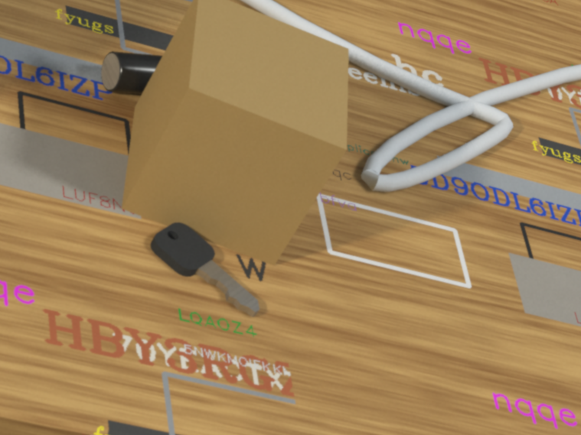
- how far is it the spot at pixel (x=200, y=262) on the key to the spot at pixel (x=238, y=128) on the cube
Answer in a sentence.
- Taking depth into account, the spot at pixel (x=200, y=262) on the key and the spot at pixel (x=238, y=128) on the cube are 4.9 centimeters apart.
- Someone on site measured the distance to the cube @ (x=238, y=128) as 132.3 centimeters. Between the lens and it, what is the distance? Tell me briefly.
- Measured from the camera, the cube @ (x=238, y=128) is 132.3 centimeters away.
